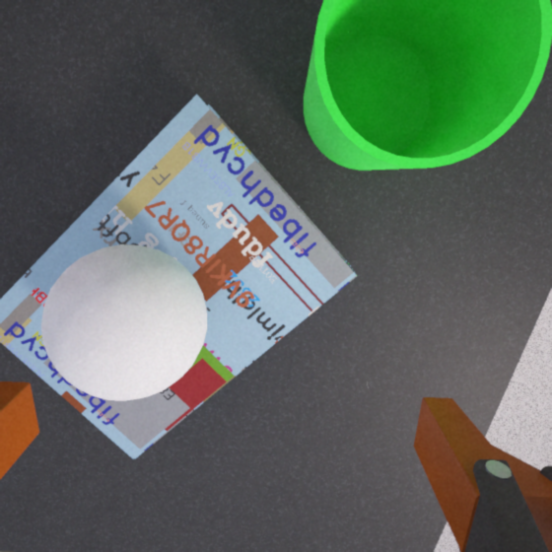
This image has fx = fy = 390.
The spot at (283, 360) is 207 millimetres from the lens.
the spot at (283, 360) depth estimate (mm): 207
